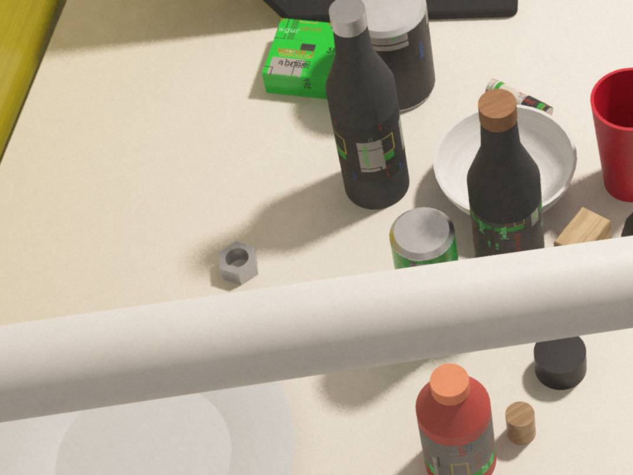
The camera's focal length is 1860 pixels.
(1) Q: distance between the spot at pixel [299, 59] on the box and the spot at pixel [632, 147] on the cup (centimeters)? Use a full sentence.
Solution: The distance from the spot at pixel [299, 59] on the box to the spot at pixel [632, 147] on the cup is 35.3 centimetres.
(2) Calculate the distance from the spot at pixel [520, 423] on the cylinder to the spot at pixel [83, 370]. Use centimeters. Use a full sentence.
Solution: Going straight from the spot at pixel [520, 423] on the cylinder to the spot at pixel [83, 370] covers 53.3 centimetres.
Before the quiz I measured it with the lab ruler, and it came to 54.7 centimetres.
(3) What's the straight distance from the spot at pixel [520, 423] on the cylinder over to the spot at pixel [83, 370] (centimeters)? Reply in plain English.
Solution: Straight-line distance, the spot at pixel [520, 423] on the cylinder to the spot at pixel [83, 370]: 54.7 centimetres.
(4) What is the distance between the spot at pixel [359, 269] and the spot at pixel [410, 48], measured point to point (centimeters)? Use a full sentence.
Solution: The vector from the spot at pixel [359, 269] to the spot at pixel [410, 48] has a length of 21.4 centimetres.
